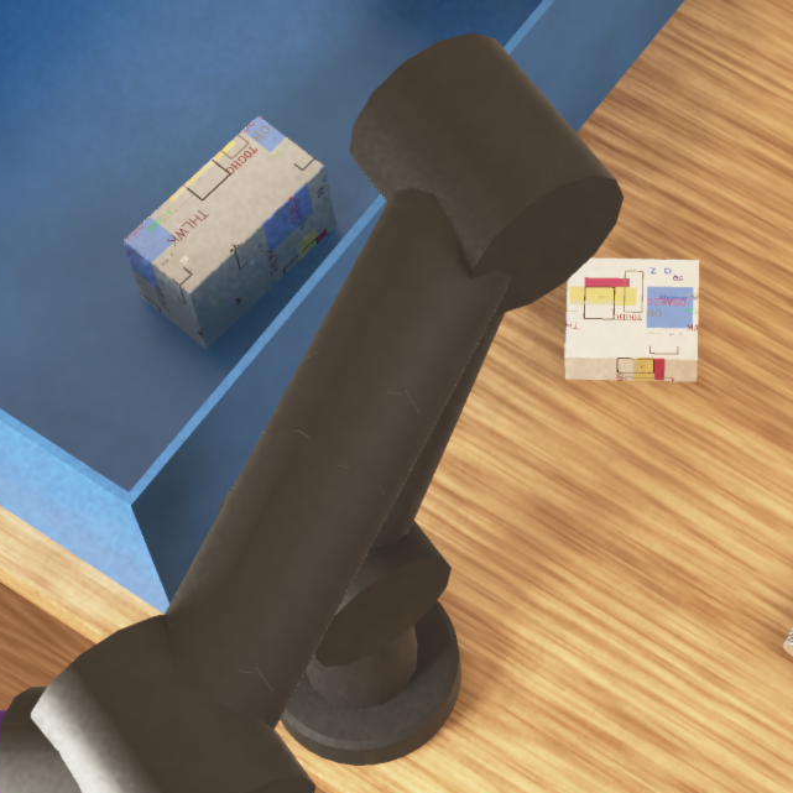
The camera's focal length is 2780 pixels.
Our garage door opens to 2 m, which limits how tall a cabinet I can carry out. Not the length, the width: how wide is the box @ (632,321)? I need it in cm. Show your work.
Depth ~ 175.9 cm
Edge pixels: (566, 318), (696, 320)
Apparent size = sqrt((696 - 566)**2 + (320 - 318)**2) = 130 px
Actual size = depth * apparent size / focal length = 175.9 * 130 / 2780 = 8.2 cm
